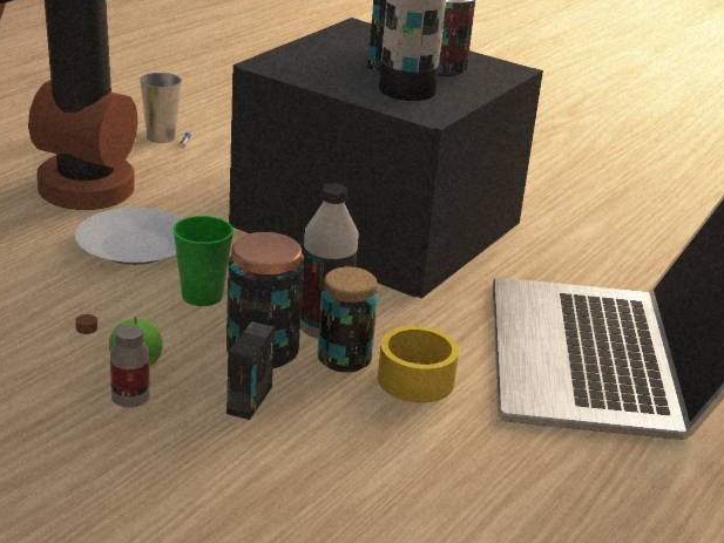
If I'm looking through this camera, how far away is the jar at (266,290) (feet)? The jar at (266,290) sits about 4.6 ft away.
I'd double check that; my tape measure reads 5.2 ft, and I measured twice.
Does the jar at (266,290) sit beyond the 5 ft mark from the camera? yep
